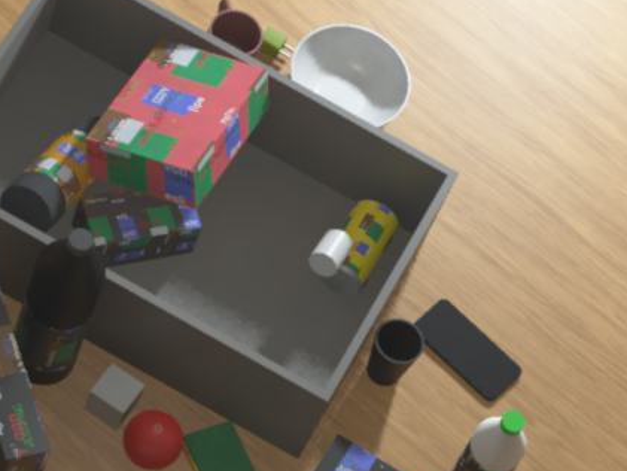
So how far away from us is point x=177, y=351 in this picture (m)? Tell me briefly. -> Measured from the camera, point x=177, y=351 is 4.2 meters away.
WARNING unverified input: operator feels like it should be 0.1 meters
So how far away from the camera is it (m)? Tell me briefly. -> The depth of point x=177, y=351 is 4.2 meters.
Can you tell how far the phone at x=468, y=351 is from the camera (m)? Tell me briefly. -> Measured from the camera, the phone at x=468, y=351 is 4.4 meters away.
